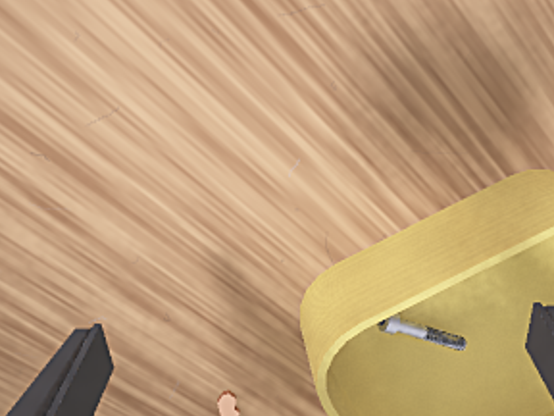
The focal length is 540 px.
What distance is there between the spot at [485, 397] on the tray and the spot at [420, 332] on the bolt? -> Around 5.2 cm.
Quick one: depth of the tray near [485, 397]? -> Around 20 cm.
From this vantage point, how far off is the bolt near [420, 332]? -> Around 17.6 cm.
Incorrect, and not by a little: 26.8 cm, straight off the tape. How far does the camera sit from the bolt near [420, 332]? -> 26.8 cm.
